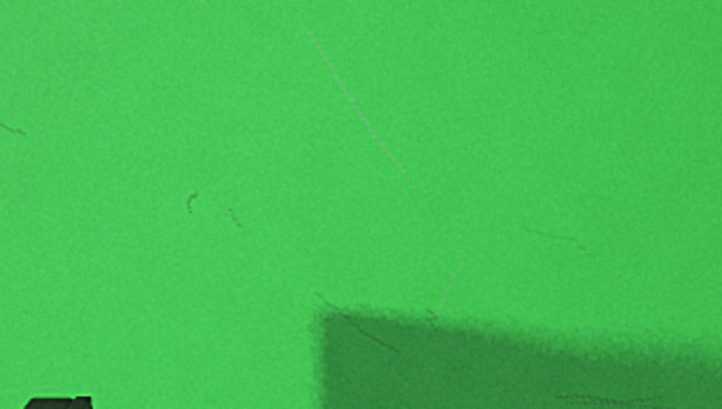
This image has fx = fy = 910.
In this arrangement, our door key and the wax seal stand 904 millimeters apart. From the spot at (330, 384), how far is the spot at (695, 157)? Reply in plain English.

Straight-line distance, the spot at (330, 384) to the spot at (695, 157): 71 millimeters.

